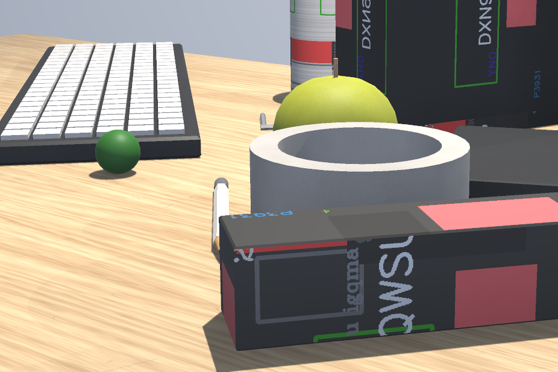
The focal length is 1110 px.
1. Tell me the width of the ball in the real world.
Around 2.5cm across.
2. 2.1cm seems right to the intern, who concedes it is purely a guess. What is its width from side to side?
My estimate is 2.5cm.
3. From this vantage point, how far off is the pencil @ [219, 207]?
Somewhere near 56cm.
